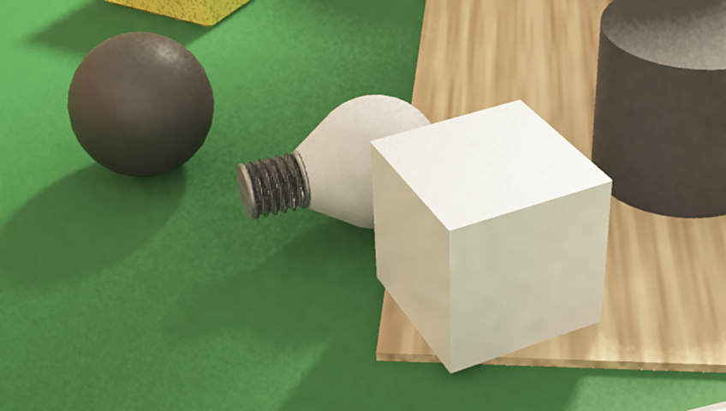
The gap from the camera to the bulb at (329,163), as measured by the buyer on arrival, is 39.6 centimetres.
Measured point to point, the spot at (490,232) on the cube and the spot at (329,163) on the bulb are 7.5 centimetres apart.
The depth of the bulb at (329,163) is 39.6 centimetres.
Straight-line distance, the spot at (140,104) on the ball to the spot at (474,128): 11.9 centimetres.
